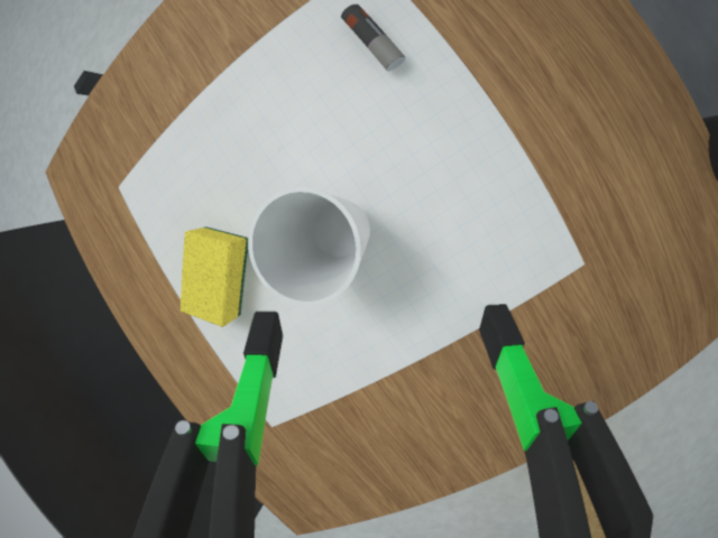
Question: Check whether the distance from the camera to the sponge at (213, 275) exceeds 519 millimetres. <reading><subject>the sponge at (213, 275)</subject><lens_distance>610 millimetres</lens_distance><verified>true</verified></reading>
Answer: Yes

